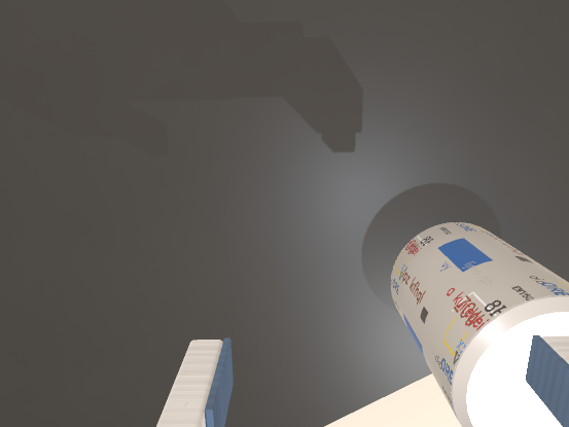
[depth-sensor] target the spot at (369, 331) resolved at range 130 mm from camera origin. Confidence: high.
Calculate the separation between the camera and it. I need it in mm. It's 130 mm away.
